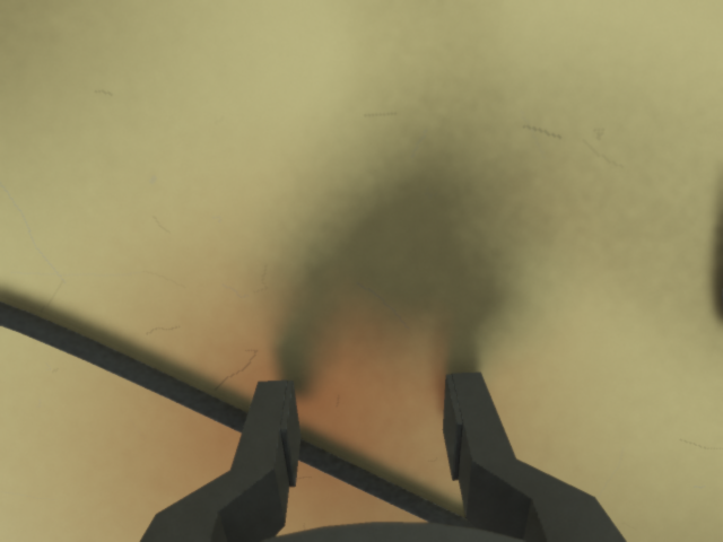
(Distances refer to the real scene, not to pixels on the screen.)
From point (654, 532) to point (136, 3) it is 20.8 centimeters.
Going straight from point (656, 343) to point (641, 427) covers 3 centimeters.
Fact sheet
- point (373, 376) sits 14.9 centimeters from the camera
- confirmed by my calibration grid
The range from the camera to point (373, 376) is 14.9 centimeters.
